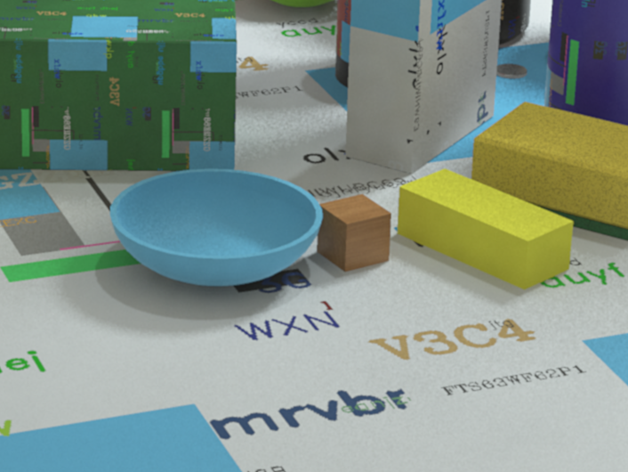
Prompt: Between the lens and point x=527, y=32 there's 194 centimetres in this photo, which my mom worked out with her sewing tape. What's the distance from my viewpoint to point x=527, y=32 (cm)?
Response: 194 centimeters

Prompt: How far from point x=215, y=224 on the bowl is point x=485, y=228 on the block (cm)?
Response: 17.4 centimeters

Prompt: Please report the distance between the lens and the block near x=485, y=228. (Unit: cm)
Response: 154.5 centimeters

